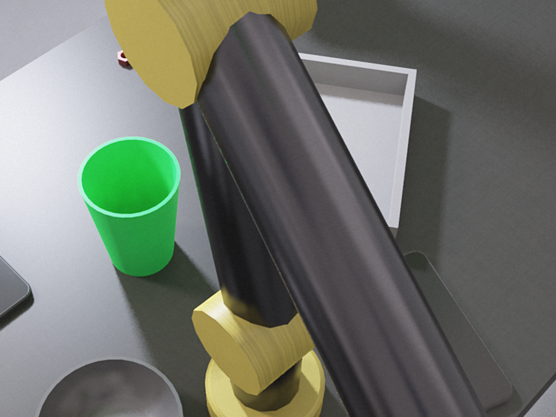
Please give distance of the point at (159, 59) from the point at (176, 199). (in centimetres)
32.7
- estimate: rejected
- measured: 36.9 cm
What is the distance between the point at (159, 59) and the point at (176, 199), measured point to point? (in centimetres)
36.9
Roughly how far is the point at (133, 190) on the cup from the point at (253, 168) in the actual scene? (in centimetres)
47.7
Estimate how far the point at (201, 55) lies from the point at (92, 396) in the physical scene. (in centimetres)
46.9
